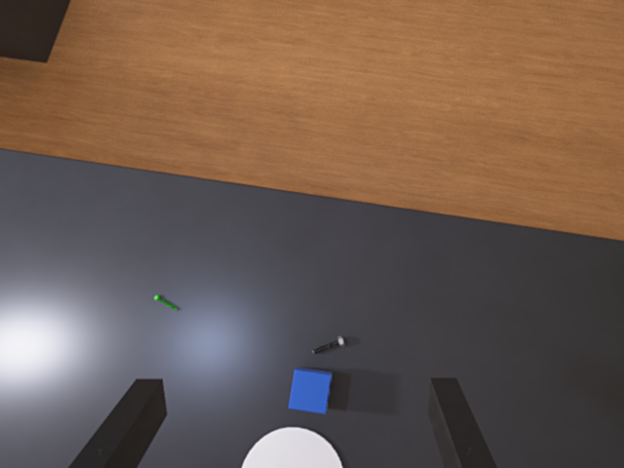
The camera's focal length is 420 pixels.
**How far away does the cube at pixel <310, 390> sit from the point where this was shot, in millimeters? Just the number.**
387

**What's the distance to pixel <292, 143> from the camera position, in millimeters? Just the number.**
1218

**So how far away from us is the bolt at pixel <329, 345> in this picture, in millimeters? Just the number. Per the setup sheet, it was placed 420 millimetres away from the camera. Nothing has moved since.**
420

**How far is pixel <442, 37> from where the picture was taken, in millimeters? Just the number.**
1260

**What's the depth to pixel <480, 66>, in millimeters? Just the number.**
1226

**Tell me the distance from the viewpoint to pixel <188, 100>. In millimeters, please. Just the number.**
1269

